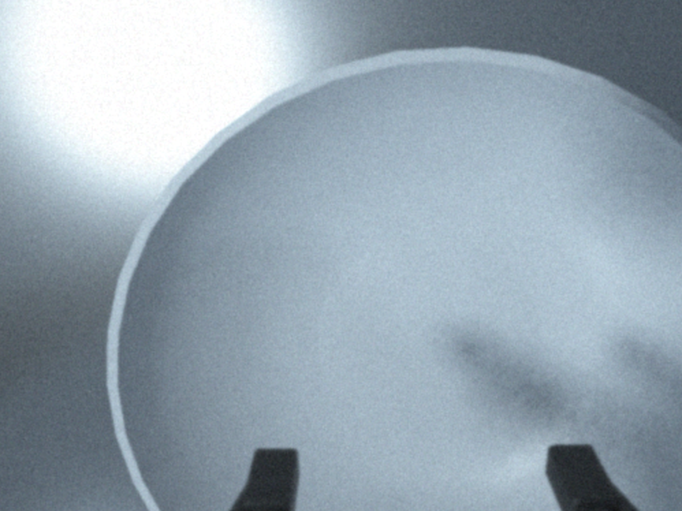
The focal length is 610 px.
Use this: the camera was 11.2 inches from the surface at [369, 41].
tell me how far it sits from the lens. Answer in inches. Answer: 11.2 inches
